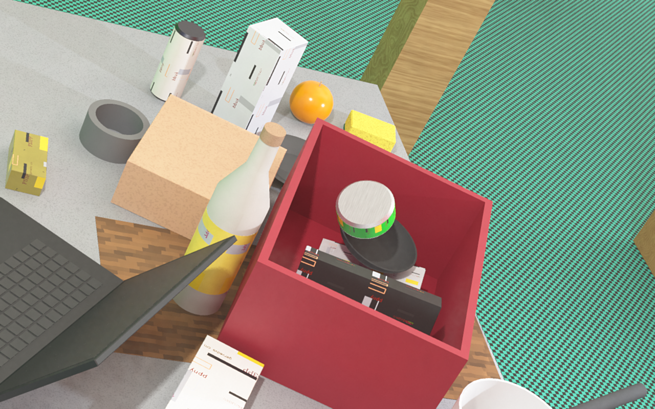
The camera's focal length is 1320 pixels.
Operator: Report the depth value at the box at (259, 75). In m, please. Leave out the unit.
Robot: 2.12
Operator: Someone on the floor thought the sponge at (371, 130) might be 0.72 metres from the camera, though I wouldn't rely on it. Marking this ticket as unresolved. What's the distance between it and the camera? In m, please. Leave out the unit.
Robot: 2.33
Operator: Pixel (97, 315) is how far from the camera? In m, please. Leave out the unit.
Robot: 1.65
